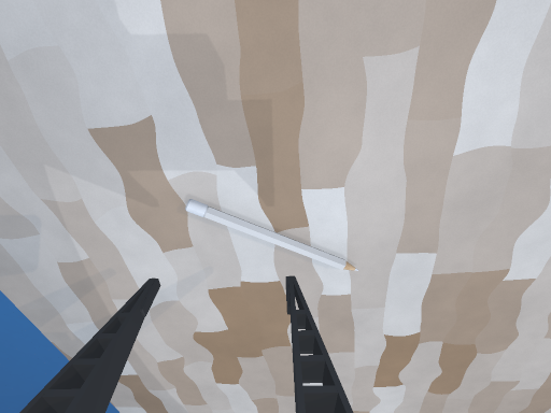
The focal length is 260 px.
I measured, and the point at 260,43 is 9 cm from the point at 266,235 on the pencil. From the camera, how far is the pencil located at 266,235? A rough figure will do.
That's 15 cm.
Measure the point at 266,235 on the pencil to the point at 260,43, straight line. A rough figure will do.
I get 9 cm.
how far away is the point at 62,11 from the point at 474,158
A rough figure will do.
I get 19 cm.
